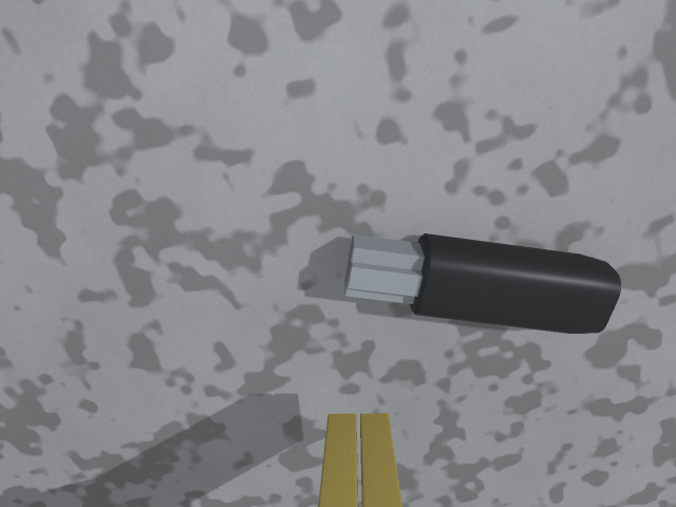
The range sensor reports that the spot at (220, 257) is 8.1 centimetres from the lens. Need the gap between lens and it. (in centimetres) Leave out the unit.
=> 8.1
